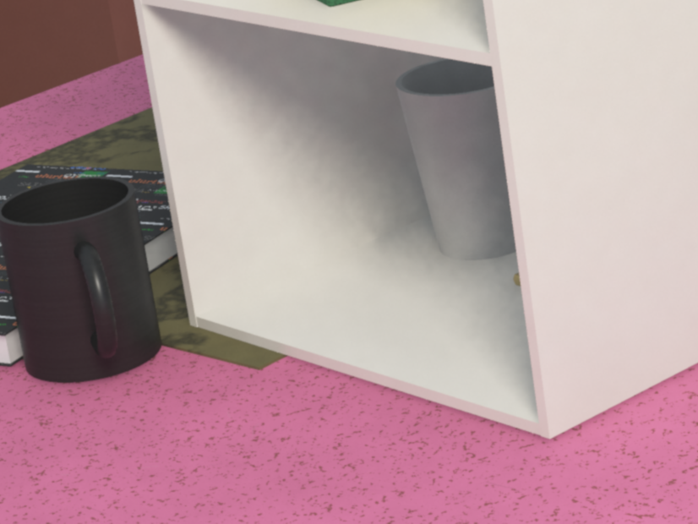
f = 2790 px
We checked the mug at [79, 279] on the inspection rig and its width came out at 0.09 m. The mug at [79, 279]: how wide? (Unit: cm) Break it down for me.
Actual span ≈ 9.0 cm (given)
Answer: 9.0 cm
